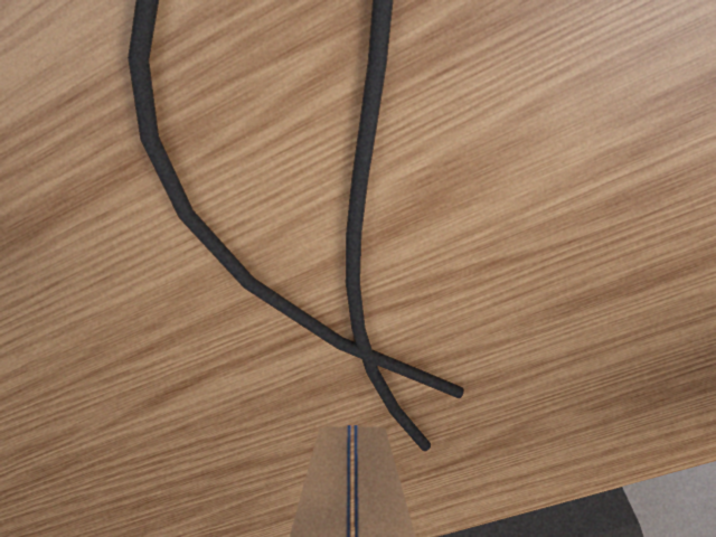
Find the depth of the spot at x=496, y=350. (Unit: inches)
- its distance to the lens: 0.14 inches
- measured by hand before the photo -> That 0.14 inches doesn't fit this picture. I'd estimate 10.1 inches.
